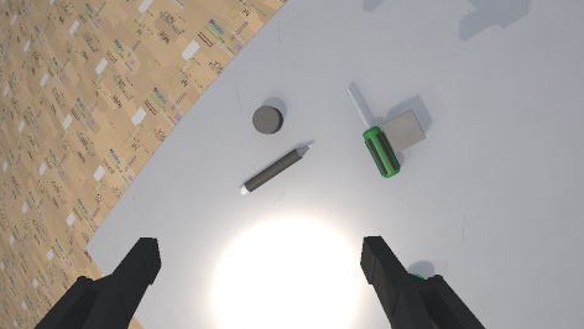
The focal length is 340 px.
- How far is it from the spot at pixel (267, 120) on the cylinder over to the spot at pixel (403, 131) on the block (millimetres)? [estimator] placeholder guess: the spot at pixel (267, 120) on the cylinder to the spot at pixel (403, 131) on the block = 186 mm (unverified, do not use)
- 175 mm
